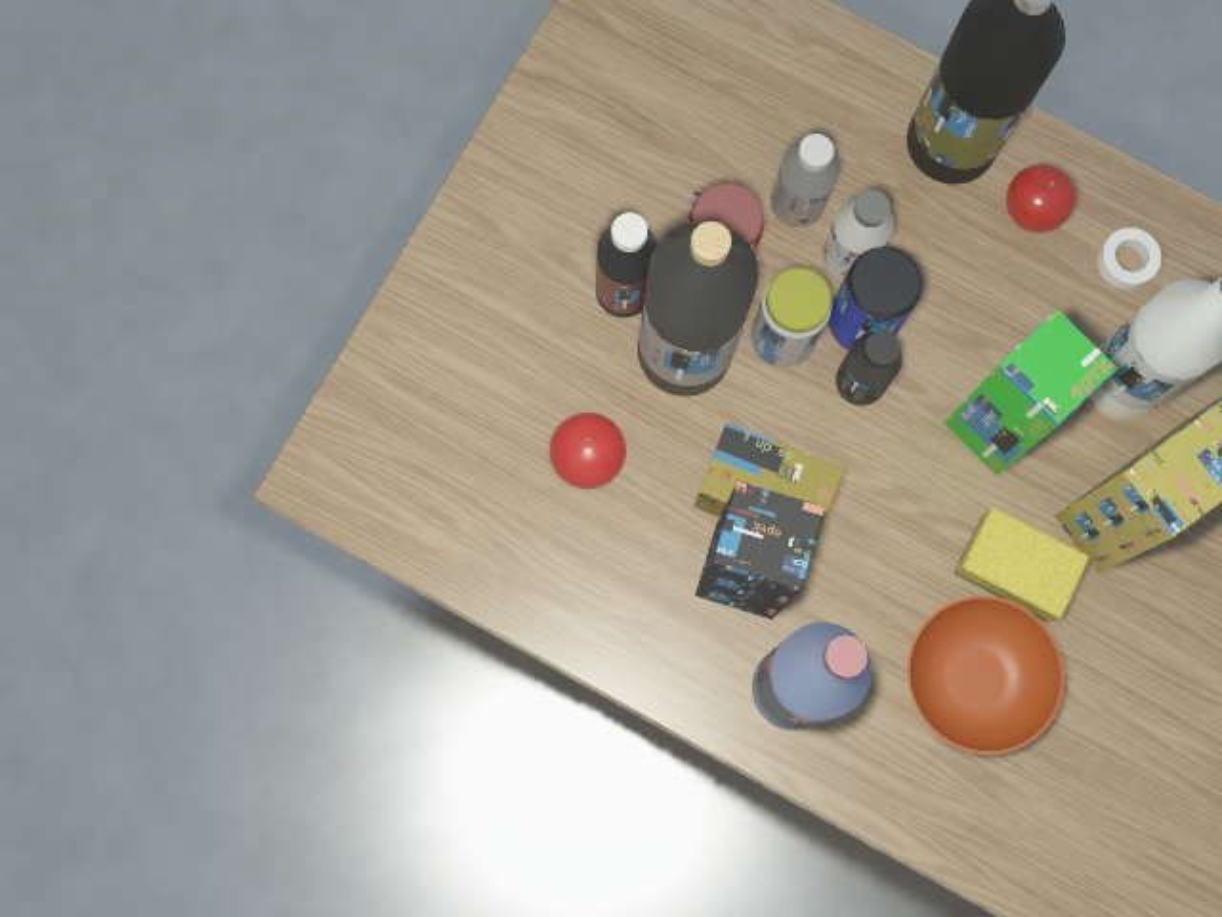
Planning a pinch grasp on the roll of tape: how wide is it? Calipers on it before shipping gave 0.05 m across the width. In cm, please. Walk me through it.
Actual size = 5.0 cm (as stated)
There's nothing to calculate: the width is 5.0 cm.
